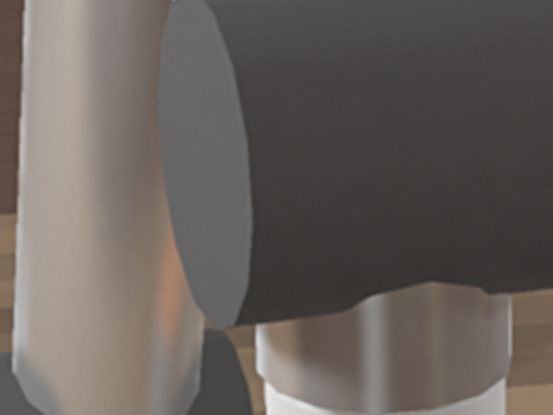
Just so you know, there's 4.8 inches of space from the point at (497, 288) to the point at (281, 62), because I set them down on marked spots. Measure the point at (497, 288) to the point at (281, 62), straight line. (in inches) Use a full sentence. Measured in 3D, the distance from the point at (497, 288) to the point at (281, 62) is 4.8 inches.
